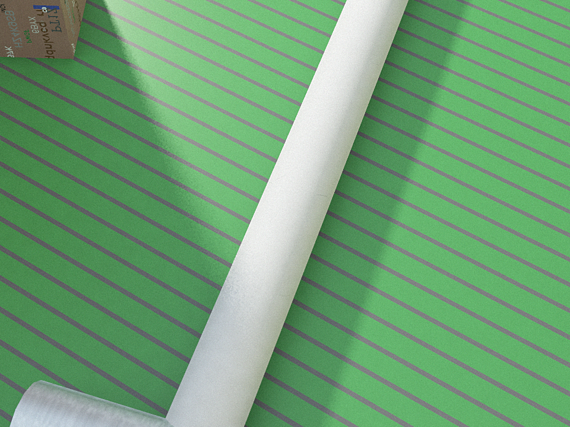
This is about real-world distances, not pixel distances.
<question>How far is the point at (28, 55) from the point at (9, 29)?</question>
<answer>1.6 cm</answer>
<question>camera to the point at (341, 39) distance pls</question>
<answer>44.4 cm</answer>
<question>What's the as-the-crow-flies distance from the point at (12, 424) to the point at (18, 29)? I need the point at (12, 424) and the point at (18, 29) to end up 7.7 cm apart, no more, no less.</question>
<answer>18.5 cm</answer>
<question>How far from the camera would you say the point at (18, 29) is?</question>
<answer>45.8 cm</answer>
